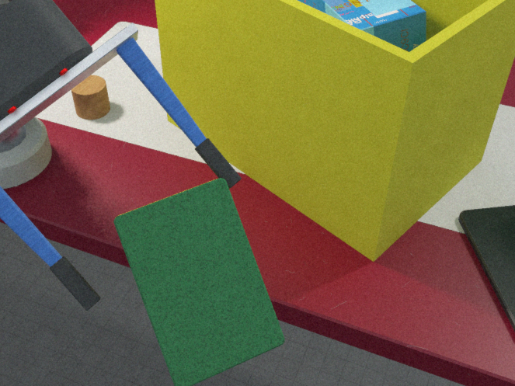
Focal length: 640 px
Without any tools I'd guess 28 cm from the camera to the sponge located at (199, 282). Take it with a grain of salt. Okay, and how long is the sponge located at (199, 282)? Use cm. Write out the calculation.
Depth ~ 36.2 cm
Edges: (168, 196), (231, 367)
Span in the image = sqrt((231 - 168)**2 + (367 - 196)**2) = 182 px
Actual span = depth * span in the image / focal length = 36.2 * 182 / 640 = 10.3 cm
